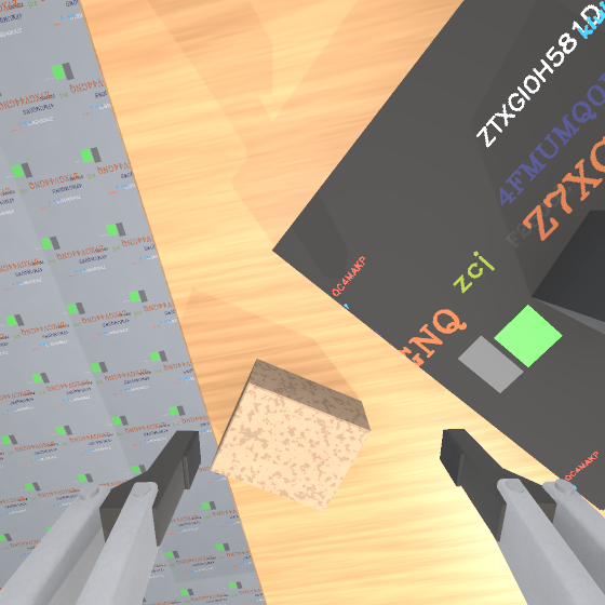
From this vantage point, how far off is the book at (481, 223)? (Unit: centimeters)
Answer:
14.5
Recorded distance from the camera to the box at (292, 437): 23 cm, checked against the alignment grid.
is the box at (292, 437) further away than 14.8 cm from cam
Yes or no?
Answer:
Yes.
